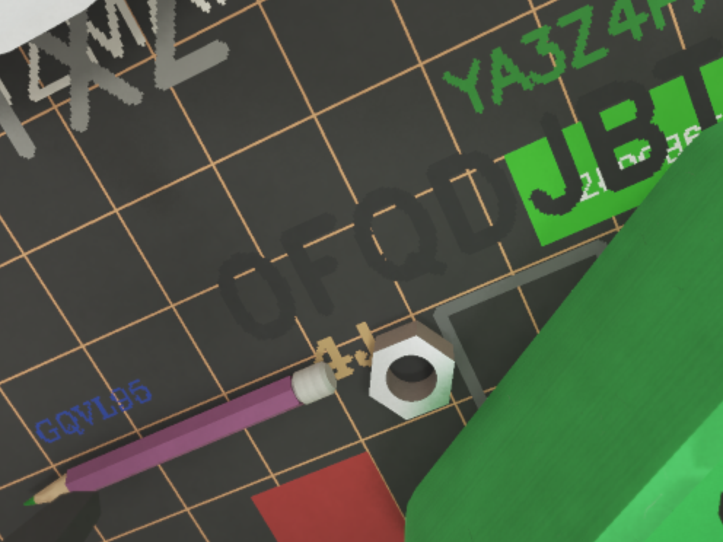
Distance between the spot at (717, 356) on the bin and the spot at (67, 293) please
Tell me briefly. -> About 147 mm, straight-line.
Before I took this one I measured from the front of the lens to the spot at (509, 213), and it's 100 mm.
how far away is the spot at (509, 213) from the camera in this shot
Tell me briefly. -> 100 mm, going by the figure you gave.
